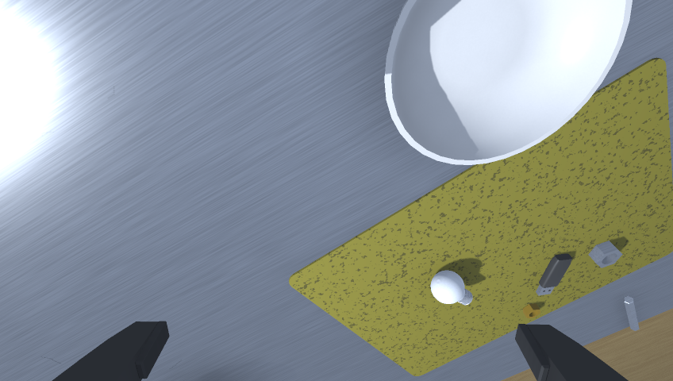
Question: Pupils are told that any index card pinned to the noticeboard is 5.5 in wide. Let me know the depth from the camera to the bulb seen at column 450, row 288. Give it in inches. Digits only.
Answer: 11.6

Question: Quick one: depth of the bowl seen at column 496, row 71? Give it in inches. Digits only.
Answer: 8.3

